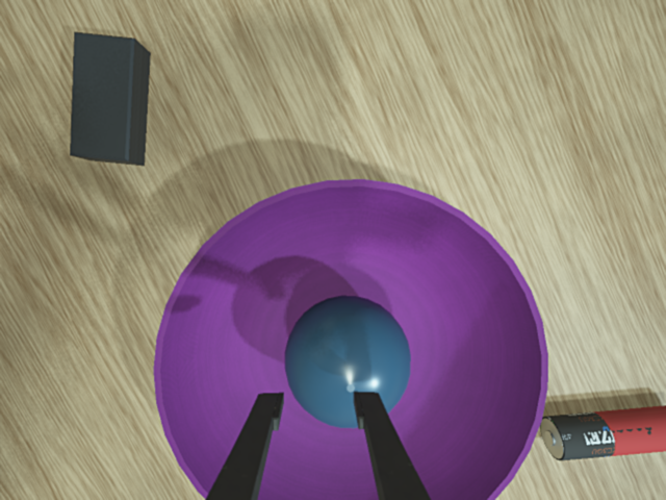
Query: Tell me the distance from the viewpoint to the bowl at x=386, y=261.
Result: Around 18 centimetres
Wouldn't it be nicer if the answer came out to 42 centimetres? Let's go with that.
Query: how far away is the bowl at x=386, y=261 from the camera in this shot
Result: Around 18 centimetres
